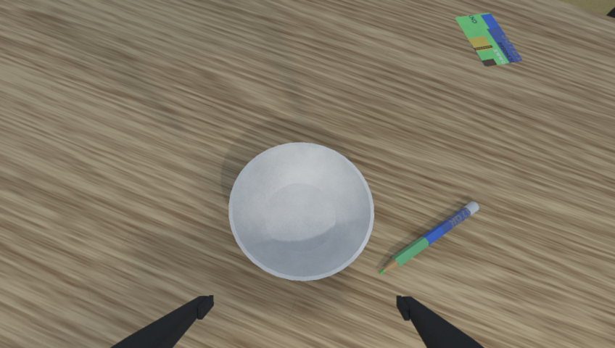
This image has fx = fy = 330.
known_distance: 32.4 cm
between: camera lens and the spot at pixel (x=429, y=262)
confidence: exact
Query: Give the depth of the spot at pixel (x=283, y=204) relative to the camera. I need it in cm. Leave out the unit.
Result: 33.2
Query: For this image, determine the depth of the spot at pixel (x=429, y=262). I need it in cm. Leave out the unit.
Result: 32.4
